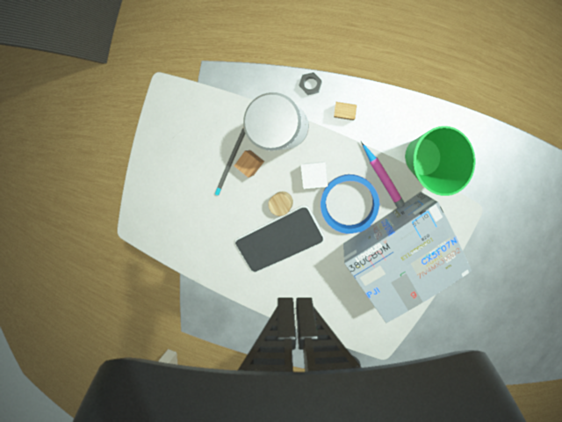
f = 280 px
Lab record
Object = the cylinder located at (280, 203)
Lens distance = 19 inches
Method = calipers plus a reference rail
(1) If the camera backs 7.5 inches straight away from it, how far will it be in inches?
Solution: 26.5 inches
